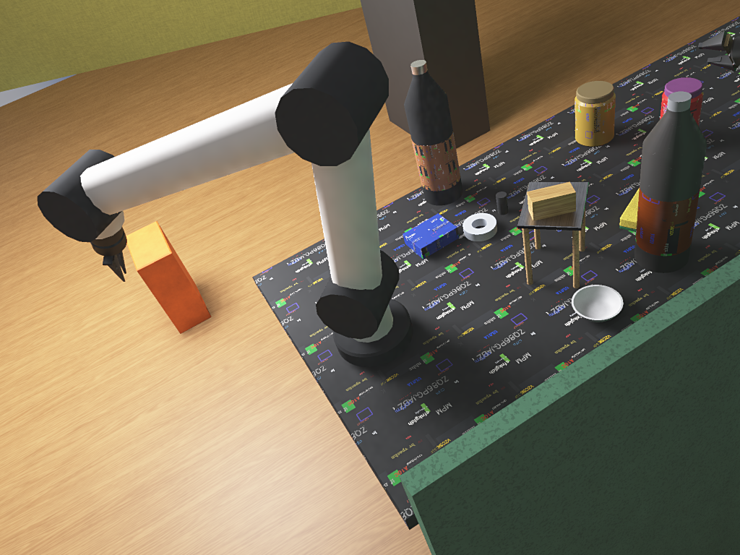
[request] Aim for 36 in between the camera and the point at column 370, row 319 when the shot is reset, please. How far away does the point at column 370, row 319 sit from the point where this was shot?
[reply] Somewhere near 37.5 in.
